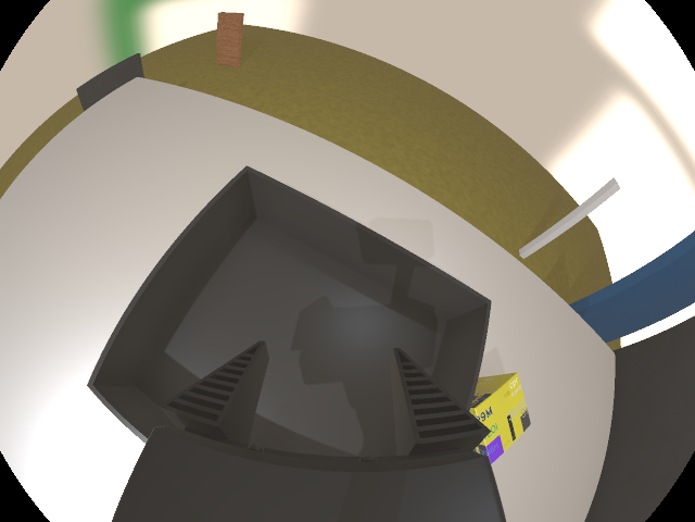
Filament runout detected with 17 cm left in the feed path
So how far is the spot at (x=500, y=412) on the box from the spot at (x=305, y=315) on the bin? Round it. 21 cm
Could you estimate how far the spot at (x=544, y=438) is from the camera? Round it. 22 cm
